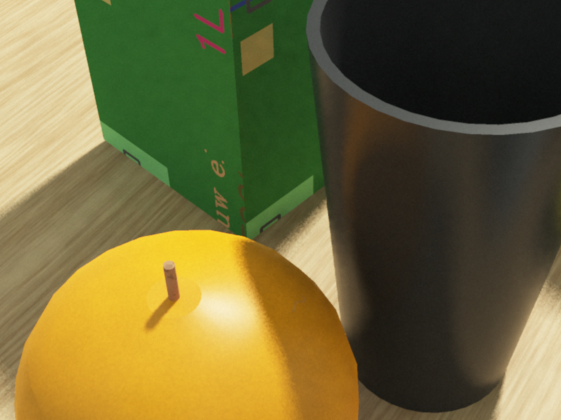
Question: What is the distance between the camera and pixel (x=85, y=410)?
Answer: About 0.189 meters

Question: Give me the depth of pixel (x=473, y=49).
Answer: About 0.239 meters

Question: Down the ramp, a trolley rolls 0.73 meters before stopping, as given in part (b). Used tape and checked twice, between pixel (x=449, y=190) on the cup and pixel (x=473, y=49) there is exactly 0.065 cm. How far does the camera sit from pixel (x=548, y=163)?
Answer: About 0.183 meters

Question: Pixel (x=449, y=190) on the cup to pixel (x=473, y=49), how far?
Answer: I think there's been a mix-up: it looks like 0.065 meters, not 0.065 cm.

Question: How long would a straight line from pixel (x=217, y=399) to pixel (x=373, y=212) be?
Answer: About 0.054 meters

